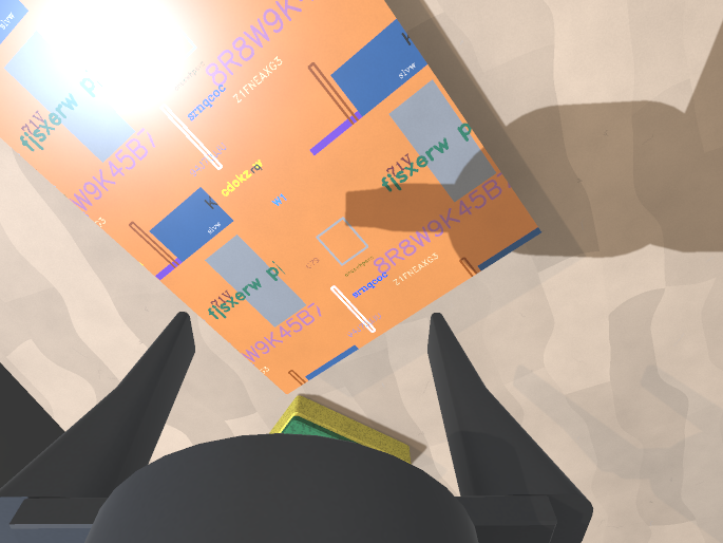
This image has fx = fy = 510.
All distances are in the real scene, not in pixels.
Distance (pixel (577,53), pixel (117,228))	23.2 centimeters.
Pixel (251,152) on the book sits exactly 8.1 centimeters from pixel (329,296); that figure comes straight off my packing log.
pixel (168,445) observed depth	35.5 centimeters.
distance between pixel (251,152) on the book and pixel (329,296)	8.1 centimeters.
